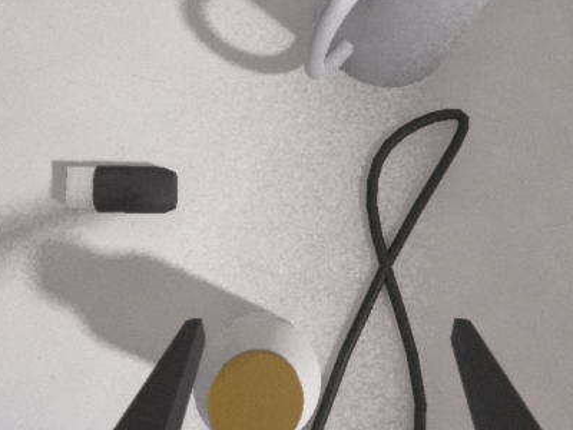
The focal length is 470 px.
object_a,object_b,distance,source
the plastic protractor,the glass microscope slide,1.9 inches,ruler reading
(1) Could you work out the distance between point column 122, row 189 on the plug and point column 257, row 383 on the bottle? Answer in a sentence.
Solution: The distance is about 6 inches.
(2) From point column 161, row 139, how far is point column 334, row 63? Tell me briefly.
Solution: Just about 4 inches.
